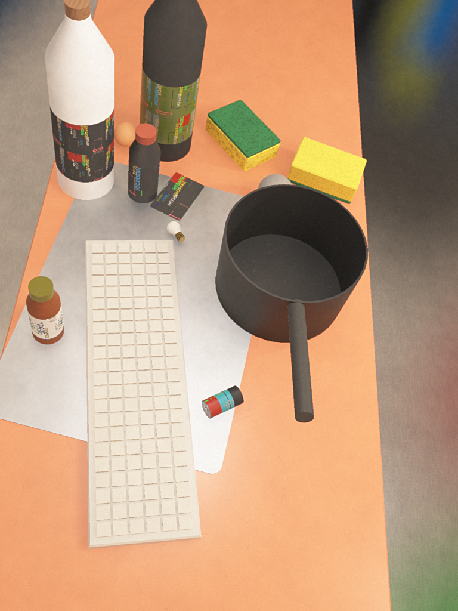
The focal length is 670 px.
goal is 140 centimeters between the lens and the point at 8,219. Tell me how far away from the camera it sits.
It's 186 centimeters away.

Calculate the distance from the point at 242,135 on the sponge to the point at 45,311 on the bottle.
About 47.2 centimeters.

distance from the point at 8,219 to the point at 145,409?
It comes to 119 centimeters.

